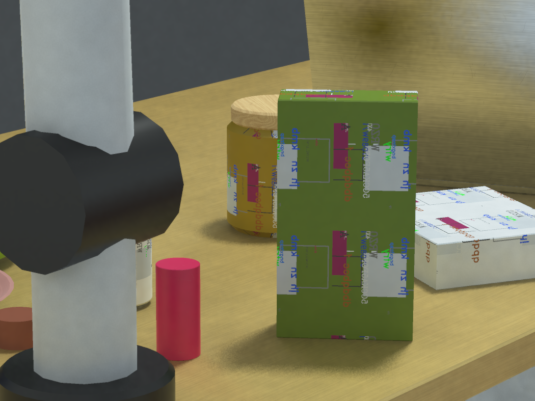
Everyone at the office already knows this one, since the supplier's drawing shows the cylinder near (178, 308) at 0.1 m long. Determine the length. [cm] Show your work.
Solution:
Real span = 10.0 cm (your figure)
Answer: 10.0 cm
